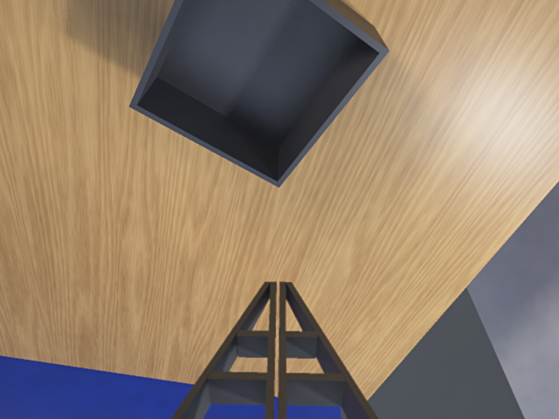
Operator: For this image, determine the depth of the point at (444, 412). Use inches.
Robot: 75 inches.
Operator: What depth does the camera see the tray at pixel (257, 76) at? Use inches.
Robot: Maybe 9.6 inches.
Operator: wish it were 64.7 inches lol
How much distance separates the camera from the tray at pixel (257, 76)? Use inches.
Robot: It's about 9.6 inches away.
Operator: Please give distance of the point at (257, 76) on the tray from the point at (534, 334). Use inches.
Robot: Just about 24.2 inches.
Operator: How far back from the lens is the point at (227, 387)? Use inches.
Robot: The depth is 3.2 inches.
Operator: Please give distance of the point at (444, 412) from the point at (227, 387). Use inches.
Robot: That's roughly 86.8 inches.
